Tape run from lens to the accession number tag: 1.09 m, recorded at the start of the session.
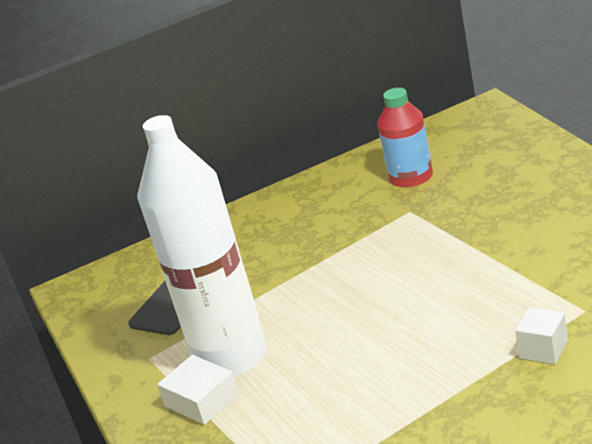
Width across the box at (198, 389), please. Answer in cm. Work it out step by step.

Depth ≈ 138.9 cm
Edges: (174, 410), (221, 368)
Apparent size = √((221 − 174)² + (410 − 368)²) = 63 px
Focal length ≈ 1260 px
True size = depth × apparent size / focal length = 138.9 × 63 / 1260 = 6.9 cm
